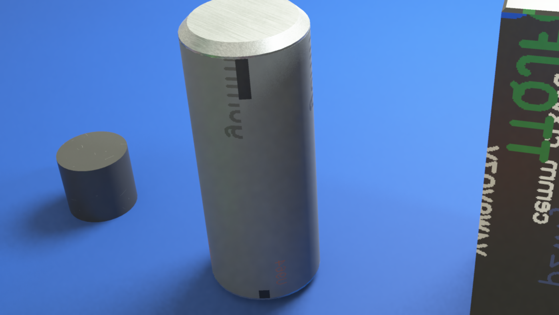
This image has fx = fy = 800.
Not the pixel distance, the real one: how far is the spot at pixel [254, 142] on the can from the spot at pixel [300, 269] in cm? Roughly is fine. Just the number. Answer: 8
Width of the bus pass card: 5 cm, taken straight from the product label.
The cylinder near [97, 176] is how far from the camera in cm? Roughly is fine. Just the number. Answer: 42
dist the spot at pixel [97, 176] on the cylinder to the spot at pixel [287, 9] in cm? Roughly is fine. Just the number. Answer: 15
